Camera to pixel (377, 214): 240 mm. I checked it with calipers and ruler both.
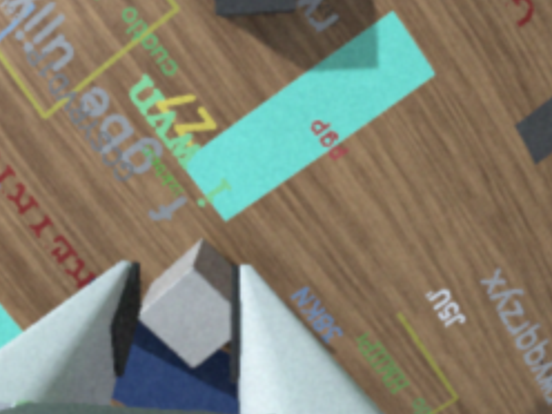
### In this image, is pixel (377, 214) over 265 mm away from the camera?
No

